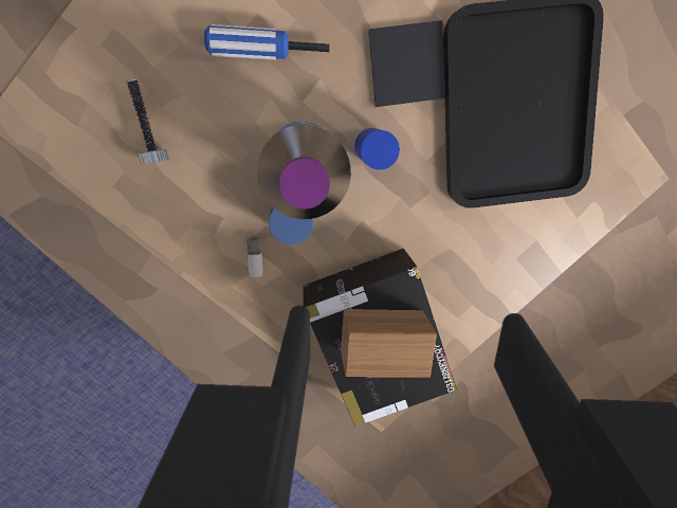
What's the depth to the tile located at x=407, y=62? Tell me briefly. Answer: Along the camera's viewing axis, the tile located at x=407, y=62 is 0.378 metres out.
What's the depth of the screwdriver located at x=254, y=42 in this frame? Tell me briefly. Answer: Seen from the camera, the screwdriver located at x=254, y=42 lies at a depth of 0.349 metres.
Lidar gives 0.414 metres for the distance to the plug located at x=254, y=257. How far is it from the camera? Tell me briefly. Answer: The range from the camera to the plug located at x=254, y=257 is 0.414 metres.
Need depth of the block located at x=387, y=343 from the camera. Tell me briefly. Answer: The camera is separated from the block located at x=387, y=343 by 0.356 metres.
